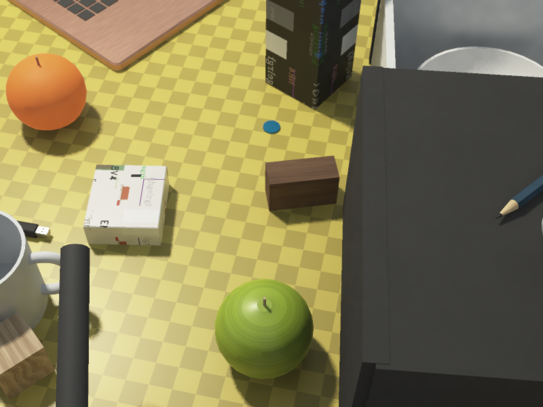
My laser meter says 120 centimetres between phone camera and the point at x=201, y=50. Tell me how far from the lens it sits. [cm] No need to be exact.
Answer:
120 centimetres
